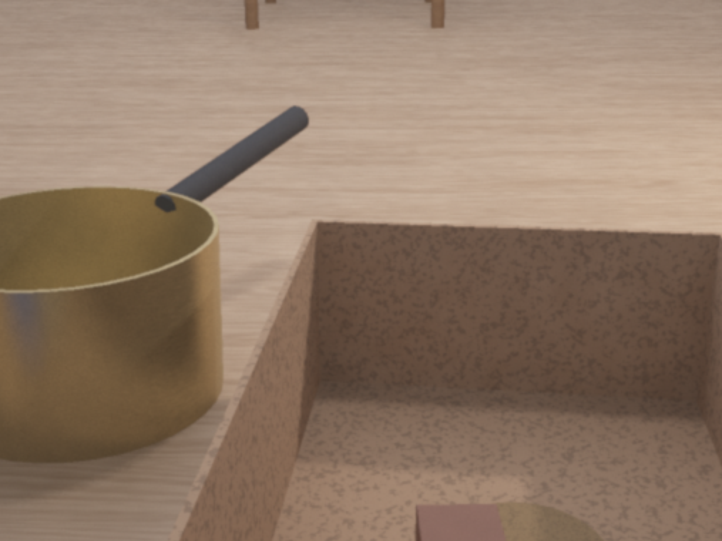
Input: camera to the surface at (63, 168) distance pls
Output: 1212 mm
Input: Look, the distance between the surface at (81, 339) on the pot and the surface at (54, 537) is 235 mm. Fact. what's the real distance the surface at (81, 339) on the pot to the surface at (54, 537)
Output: 235 mm
